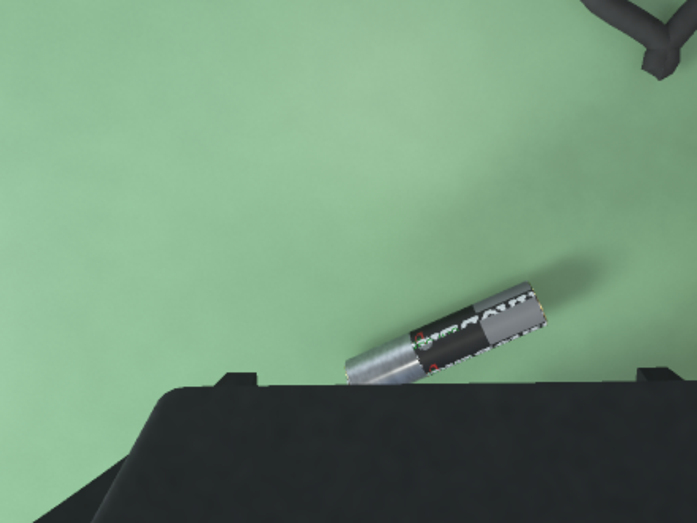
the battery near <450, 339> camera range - 15.5 cm
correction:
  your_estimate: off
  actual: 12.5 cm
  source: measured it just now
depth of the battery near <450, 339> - 12.5 cm
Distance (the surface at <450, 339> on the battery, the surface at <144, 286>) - 5.4 cm
